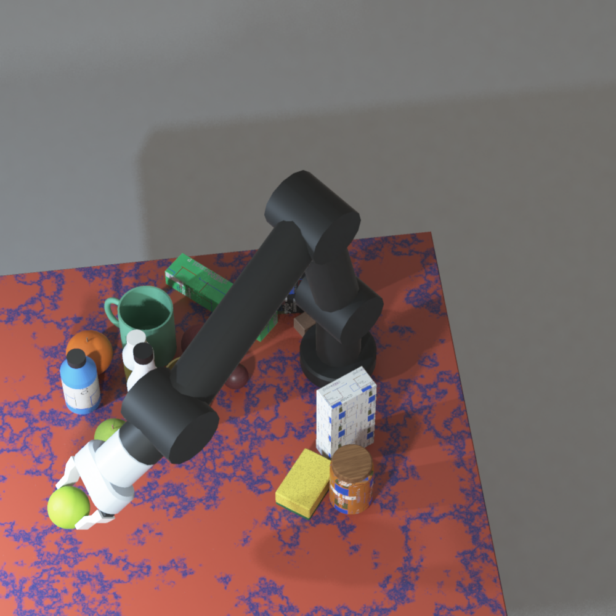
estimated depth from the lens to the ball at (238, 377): 3.31 metres
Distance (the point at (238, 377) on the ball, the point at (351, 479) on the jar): 0.3 metres
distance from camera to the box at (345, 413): 3.16 metres
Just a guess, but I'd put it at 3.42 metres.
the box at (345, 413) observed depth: 3.16 metres
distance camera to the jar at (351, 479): 3.12 metres
